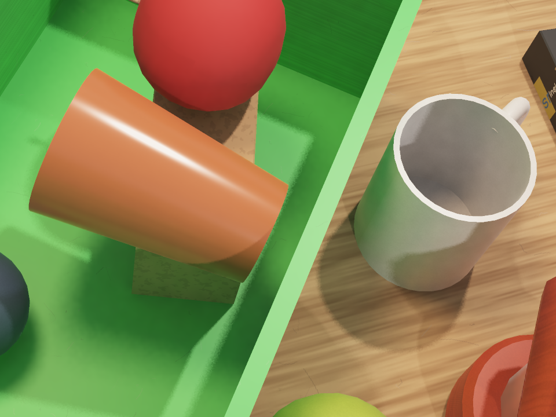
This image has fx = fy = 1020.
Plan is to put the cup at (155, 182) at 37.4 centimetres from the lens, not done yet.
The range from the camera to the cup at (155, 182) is 42.1 centimetres.
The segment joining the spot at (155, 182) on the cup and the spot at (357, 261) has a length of 16.6 centimetres.
